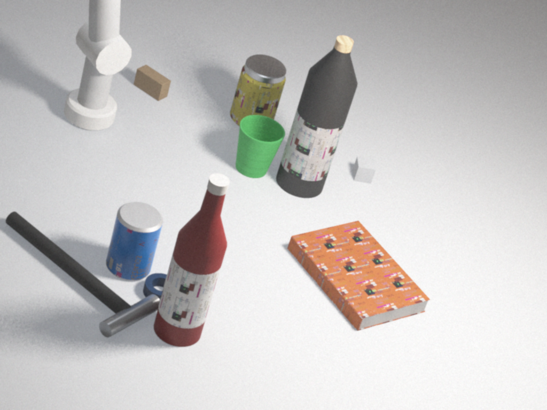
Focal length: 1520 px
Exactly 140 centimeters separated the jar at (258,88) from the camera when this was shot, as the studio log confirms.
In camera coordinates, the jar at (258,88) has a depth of 140 centimeters.
